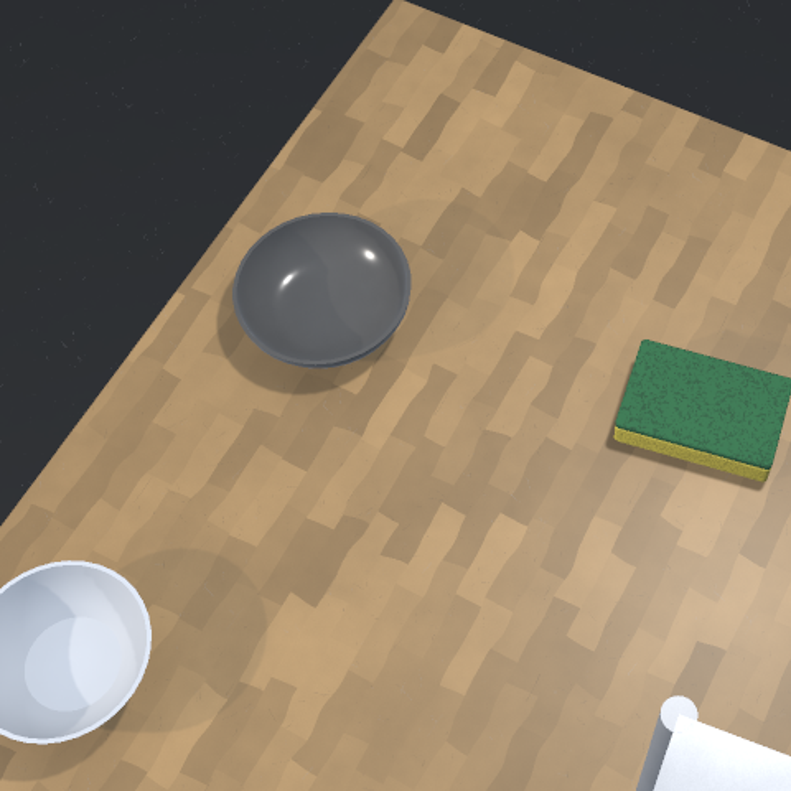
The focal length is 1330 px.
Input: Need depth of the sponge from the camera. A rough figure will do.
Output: Around 93 centimeters.
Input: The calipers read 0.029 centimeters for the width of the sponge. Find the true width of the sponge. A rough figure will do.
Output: Roughly 8 centimeters. The 0.029 centimeters figure must have the wrong number or unit.
